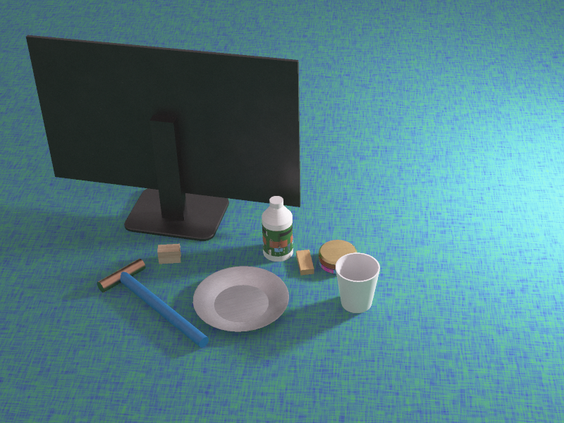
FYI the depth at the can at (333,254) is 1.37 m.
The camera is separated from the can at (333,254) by 1.37 m.
